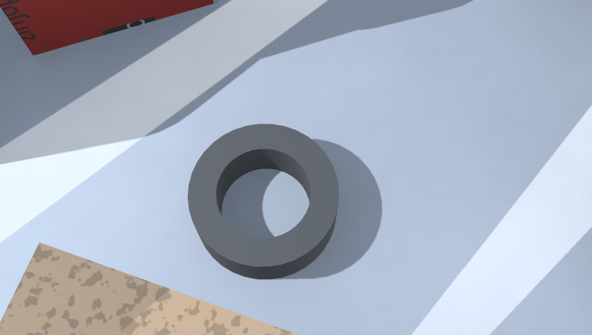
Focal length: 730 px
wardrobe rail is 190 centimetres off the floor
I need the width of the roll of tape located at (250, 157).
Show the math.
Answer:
Distance ≈ 24.4 cm
Edges: (188, 189), (337, 212)
Size in pixels = √((337 - 188)² + (212 - 189)²) = 151 px
Actual size = distance · size in pixels / focal length = 24.4 · 151 / 730 = 5.0 cm
